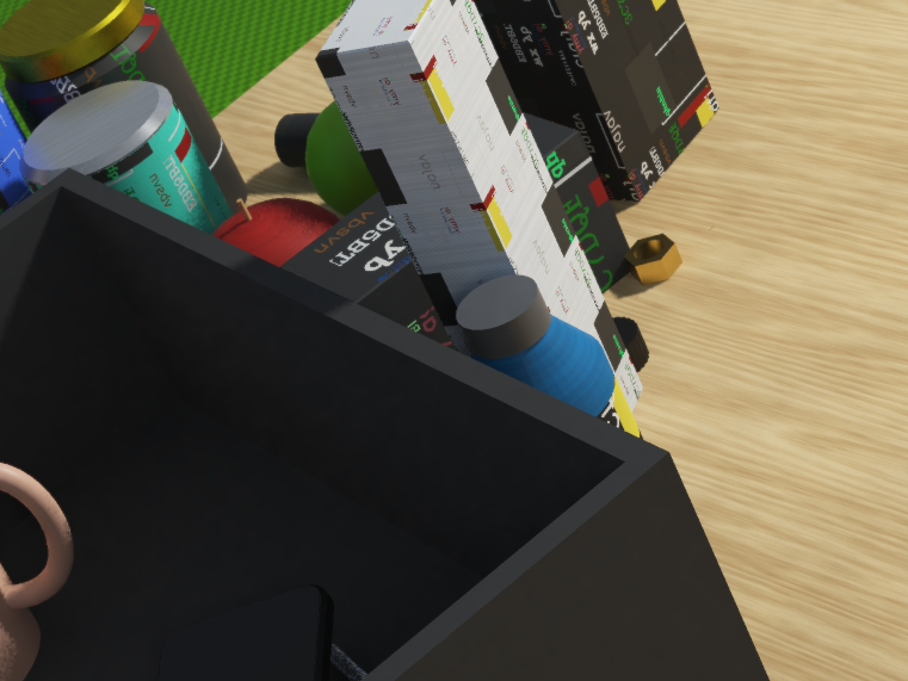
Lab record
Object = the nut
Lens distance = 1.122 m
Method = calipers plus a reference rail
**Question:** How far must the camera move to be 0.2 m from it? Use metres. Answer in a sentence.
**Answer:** Going by the figure you gave, it's 0.922 m.

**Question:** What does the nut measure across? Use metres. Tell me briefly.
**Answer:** 0.022 m wide.

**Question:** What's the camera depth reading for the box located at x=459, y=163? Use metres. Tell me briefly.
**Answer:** Depth: 0.959 m.

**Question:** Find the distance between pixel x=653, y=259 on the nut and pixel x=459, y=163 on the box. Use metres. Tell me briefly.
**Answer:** Straight line: 0.188 m.

